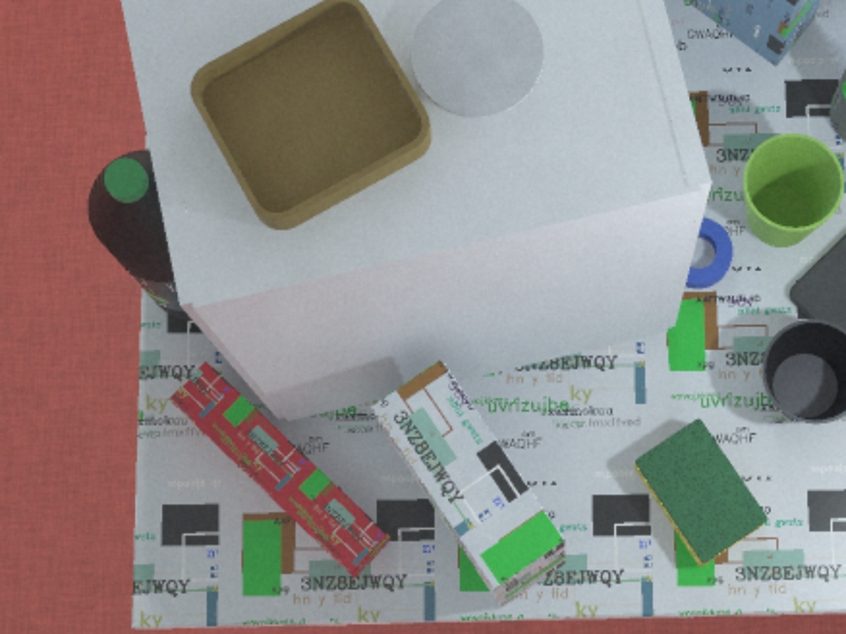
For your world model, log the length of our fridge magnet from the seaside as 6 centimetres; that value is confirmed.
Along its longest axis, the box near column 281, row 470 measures 22 centimetres.
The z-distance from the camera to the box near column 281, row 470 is 176 centimetres.
